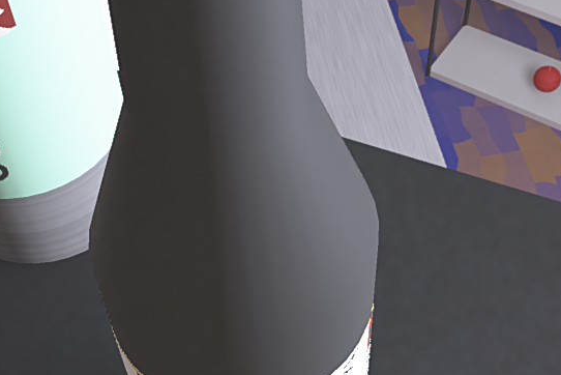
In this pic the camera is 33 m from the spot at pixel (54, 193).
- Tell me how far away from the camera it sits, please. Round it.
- I think there's been a mix-up: it looks like 33 centimetres, not 33 m.
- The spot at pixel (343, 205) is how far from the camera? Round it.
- ~17 centimetres
